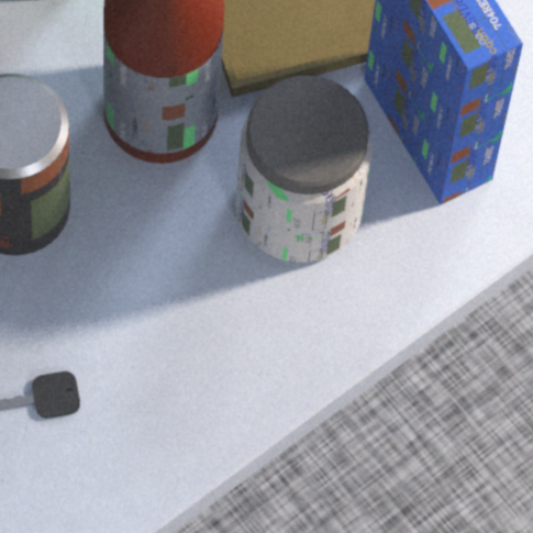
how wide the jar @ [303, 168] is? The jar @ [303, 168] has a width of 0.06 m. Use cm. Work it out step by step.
Physical span ≈ 6.0 cm (as stated)
Answer: 6.0 cm
